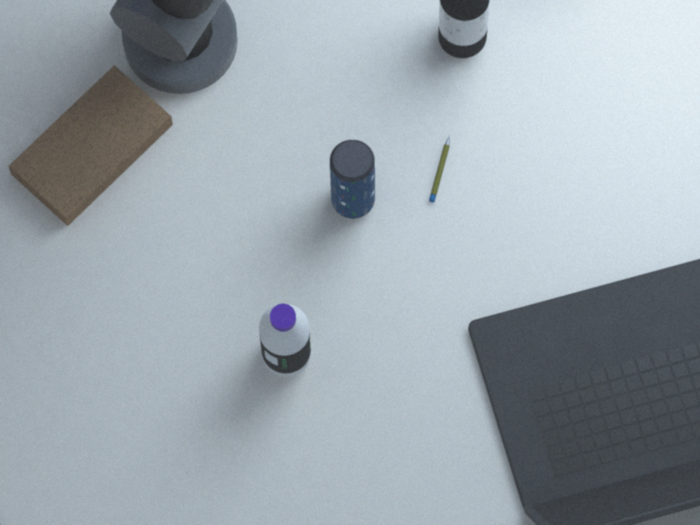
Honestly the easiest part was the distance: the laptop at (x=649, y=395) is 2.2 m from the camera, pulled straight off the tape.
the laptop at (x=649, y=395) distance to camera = 2.2 m.
